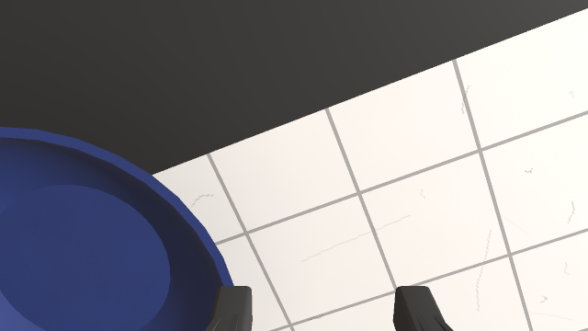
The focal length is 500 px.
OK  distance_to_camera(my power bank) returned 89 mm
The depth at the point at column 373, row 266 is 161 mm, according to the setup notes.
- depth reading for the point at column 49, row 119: 146 mm
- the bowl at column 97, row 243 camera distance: 156 mm
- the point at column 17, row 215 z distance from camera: 153 mm
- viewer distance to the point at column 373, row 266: 161 mm
